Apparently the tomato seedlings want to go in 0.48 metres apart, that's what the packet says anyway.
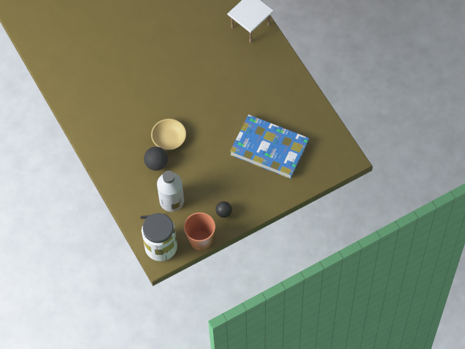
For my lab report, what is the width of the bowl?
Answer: Measured across, the bowl comes to 0.09 metres.
